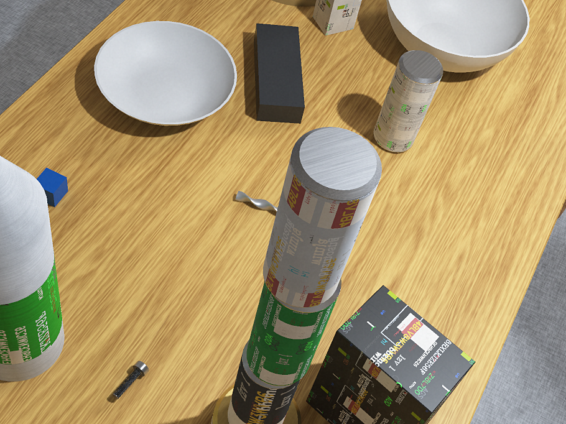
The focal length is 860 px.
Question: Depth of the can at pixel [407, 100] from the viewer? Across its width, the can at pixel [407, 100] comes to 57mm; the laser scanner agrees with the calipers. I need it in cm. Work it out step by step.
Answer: True size ≈ 5.7 cm, as given
Endpoints: (387, 92), (427, 110)
Size in pixels = √((427 - 387)² + (110 - 92)²) = 44 px
Distance = focal length × true size / size in pixels = 860 × 5.7 / 44 = 111.4 cm
